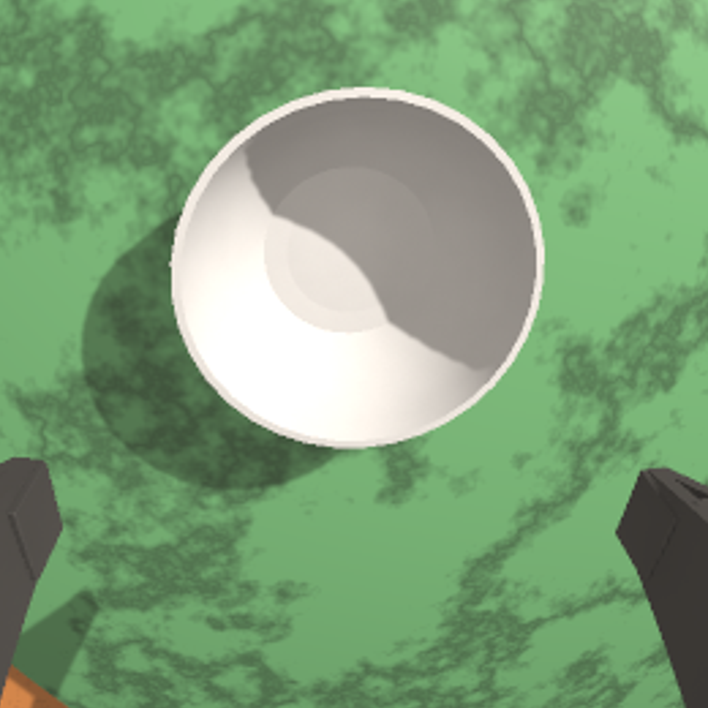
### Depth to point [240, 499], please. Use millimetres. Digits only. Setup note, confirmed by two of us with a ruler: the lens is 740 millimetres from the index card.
270

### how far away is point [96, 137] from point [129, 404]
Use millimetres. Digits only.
114

